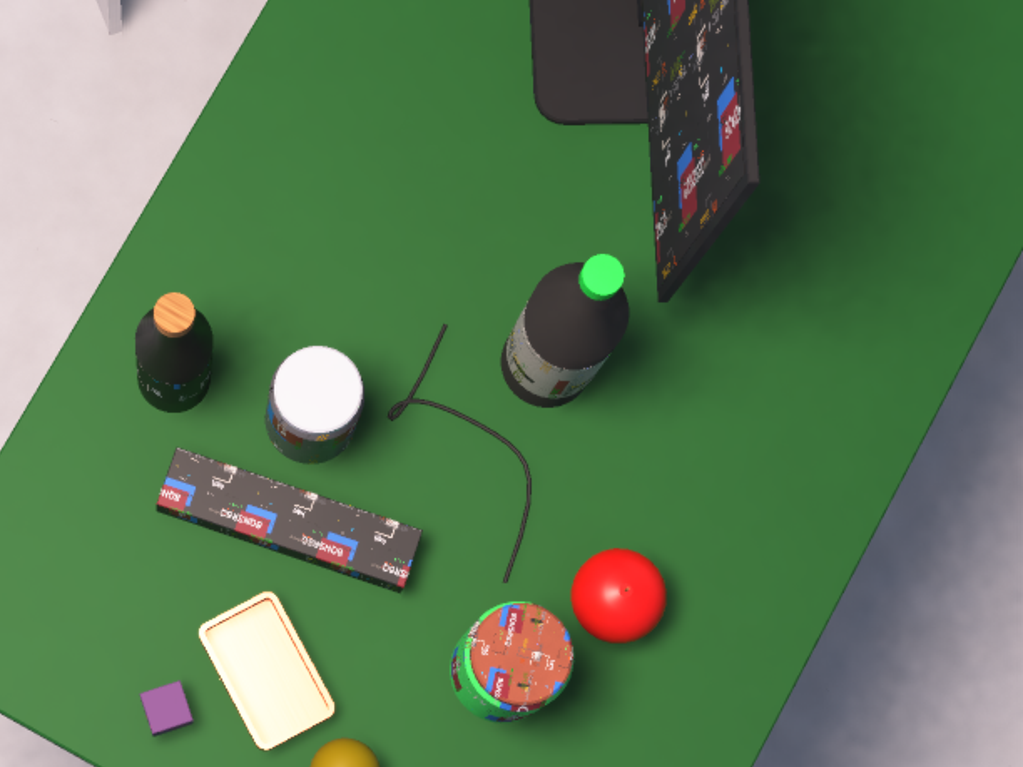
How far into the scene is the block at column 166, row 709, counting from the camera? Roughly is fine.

approx. 2.1 metres

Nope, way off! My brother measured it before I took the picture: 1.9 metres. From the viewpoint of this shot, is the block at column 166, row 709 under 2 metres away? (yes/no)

yes

